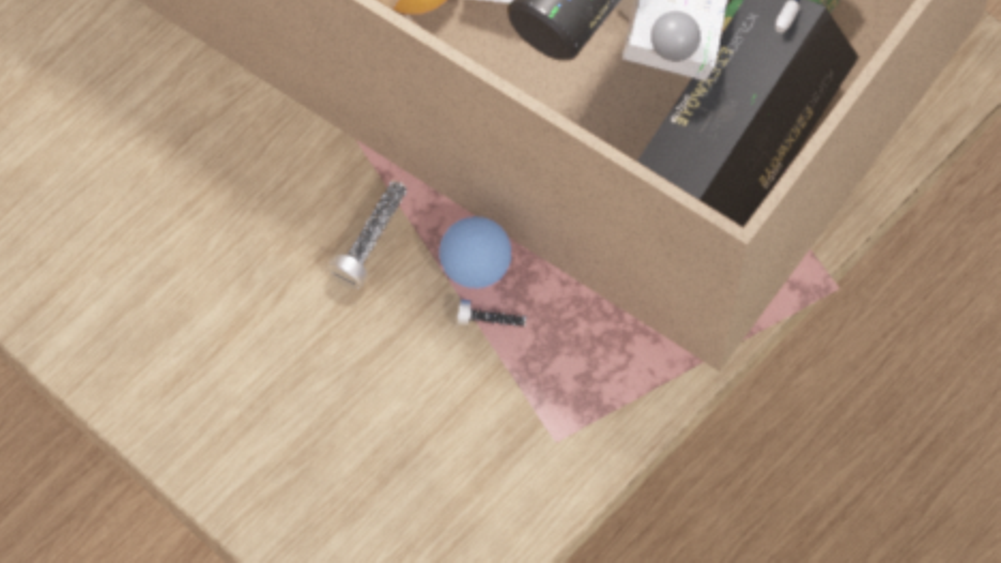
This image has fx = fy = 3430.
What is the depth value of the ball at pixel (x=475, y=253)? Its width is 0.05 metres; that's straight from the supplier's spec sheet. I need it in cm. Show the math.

Actual size: about 5.0 cm, as given
Endpoints: (441, 252), (510, 252)
Apparent size = 510 - 441 = 69 px
Distance = focal length * actual size / apparent size = 3430 * 5.0 / 69 = 248.6 cm
